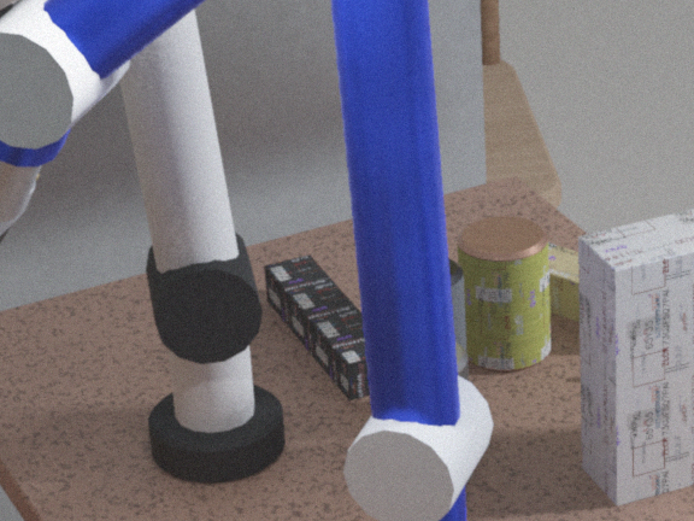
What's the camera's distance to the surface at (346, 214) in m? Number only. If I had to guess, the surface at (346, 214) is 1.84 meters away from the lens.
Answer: 2.51
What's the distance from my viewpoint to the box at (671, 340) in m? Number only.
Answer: 1.91
